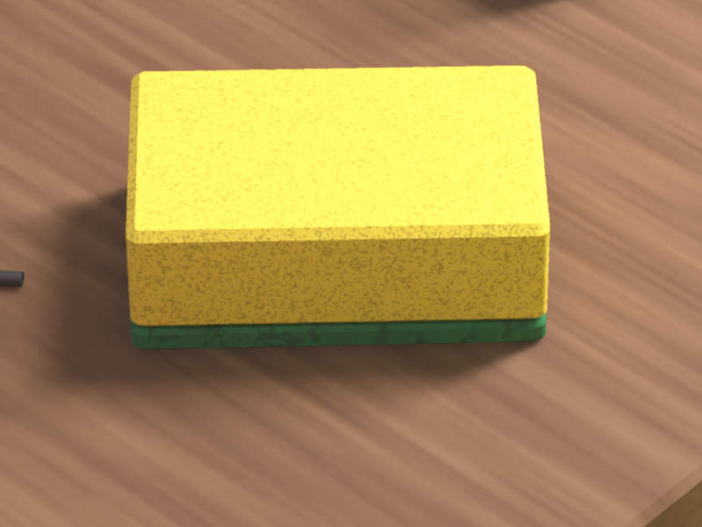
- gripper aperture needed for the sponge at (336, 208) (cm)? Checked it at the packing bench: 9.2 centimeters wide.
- 9.2 centimeters
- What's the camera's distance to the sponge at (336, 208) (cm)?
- 84.8 centimeters
